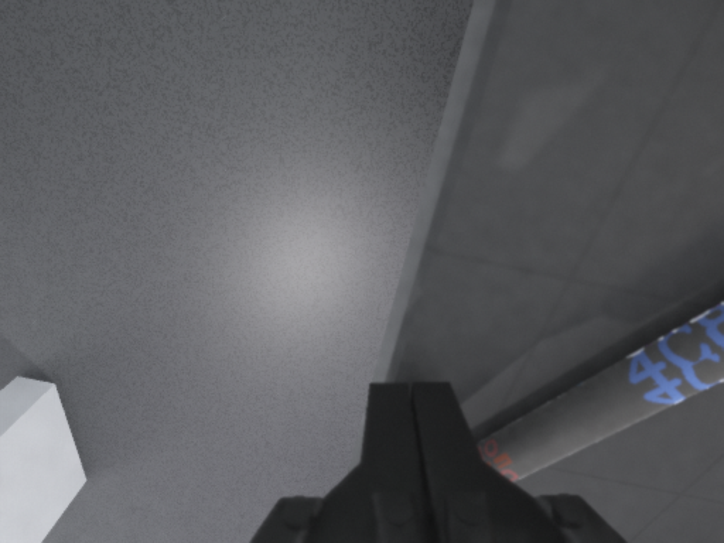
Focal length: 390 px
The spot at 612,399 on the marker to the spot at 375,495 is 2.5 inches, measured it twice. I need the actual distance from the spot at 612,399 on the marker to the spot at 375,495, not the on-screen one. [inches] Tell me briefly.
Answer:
From what you told me, 2.5 inches.
